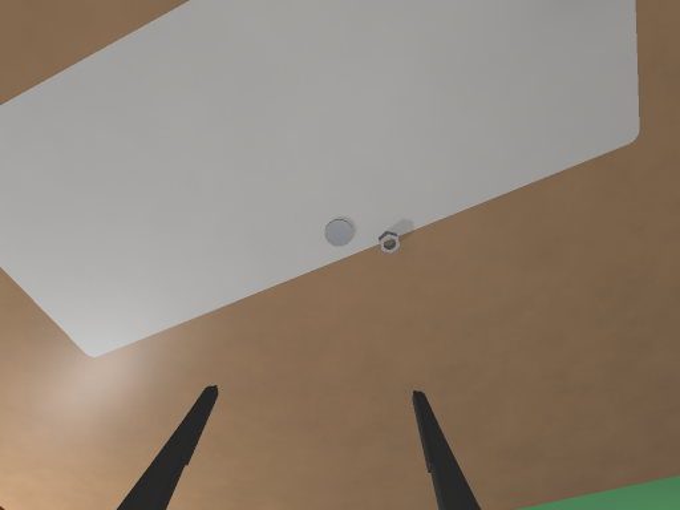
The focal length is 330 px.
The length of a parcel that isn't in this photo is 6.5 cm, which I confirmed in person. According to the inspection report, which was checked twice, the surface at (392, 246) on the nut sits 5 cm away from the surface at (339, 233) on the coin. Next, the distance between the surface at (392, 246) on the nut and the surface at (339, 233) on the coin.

5 cm

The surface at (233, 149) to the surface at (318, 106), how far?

8 cm

